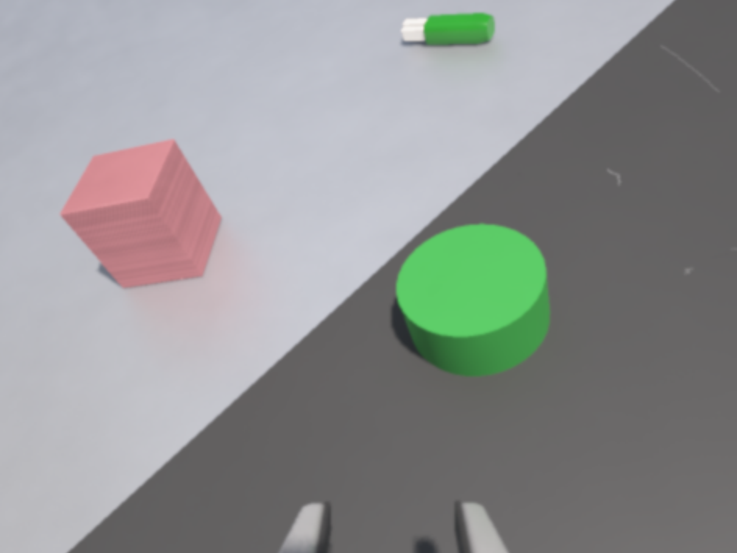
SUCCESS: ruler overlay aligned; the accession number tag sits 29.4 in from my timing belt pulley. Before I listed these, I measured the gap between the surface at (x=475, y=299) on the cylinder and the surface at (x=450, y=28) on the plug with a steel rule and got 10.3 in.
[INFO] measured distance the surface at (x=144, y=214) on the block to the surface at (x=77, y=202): 1.5 in
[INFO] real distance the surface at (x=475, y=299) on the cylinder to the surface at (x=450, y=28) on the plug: 10.3 in
